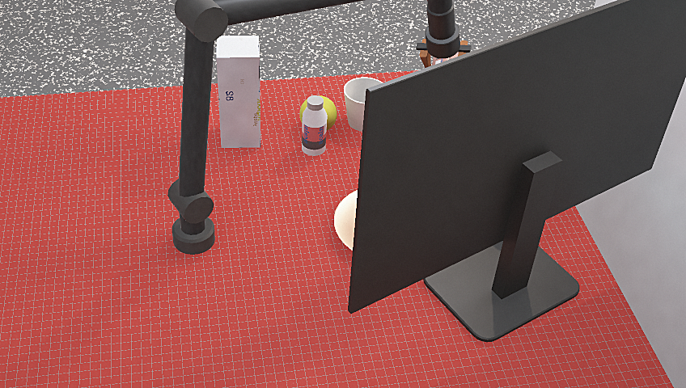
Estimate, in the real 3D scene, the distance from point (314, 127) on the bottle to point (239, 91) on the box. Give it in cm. Approximately 15.2cm.
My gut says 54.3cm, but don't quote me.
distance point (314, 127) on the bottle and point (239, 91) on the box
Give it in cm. It's about 15.2cm.
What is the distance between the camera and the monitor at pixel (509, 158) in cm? Roughly 124.5cm.
